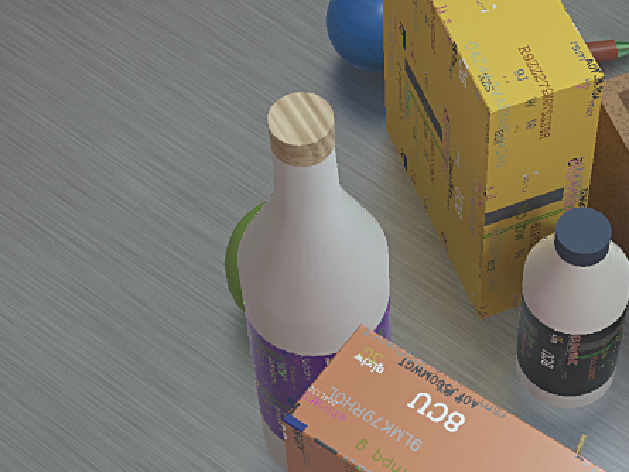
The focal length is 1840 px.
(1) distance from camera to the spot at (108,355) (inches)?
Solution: 44
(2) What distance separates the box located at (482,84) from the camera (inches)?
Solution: 37.5
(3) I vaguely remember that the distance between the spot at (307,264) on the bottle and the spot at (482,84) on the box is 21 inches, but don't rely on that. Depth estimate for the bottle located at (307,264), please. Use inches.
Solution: 35.1
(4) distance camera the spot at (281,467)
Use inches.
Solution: 42.2
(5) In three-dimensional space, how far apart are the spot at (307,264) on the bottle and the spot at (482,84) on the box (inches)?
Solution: 5.6
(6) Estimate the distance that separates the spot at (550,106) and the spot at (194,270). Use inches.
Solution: 11.4
